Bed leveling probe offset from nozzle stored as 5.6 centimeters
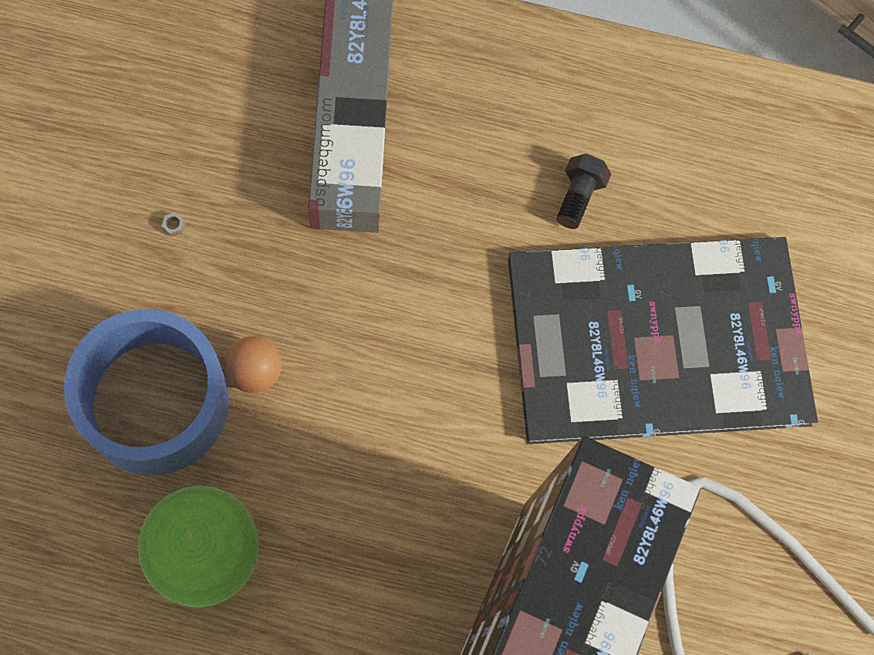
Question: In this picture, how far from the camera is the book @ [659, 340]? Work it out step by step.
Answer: Real size ≈ 18.1 cm
Endpoints: (517, 348), (802, 330)
Size in the image = √((802 - 517)² + (348 - 330)²) = 286 px
Focal length ≈ 1250 px
Depth = focal length × real size / size in the image = 1250 × 18.1 / 286 = 79.1 cm
